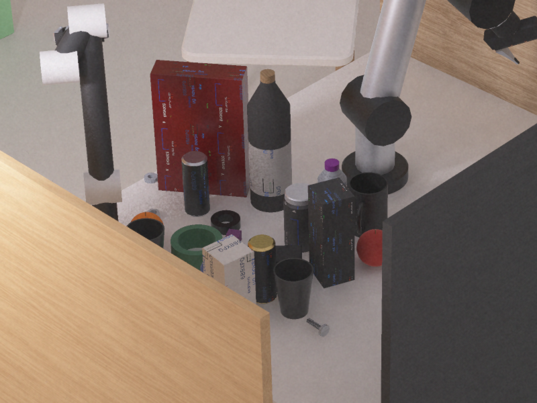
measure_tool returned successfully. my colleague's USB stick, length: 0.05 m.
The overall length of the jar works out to 0.12 m.
